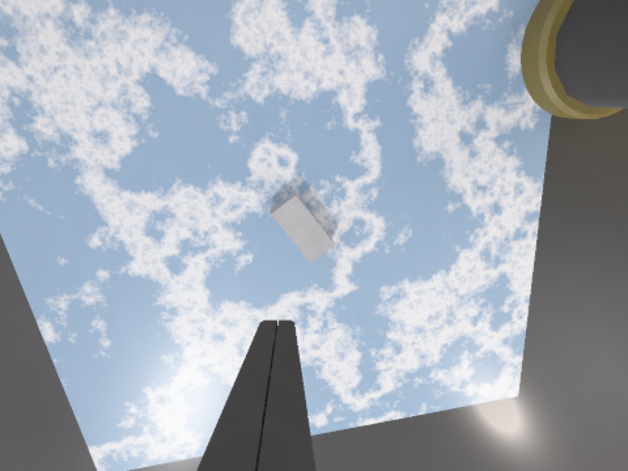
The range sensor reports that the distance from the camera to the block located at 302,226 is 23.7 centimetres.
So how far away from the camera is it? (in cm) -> 23.7 centimetres.
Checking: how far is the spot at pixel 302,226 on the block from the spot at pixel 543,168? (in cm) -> 16.8 centimetres.
